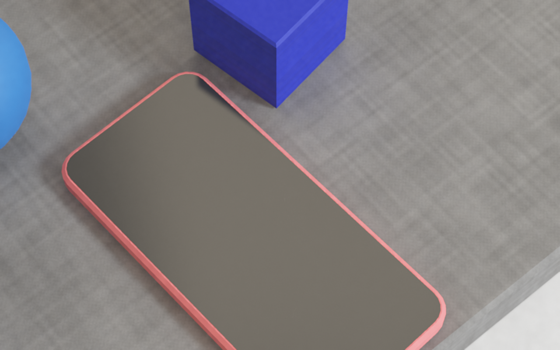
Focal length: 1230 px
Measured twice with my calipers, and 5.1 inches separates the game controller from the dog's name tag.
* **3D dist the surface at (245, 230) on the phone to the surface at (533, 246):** 4.2 inches.
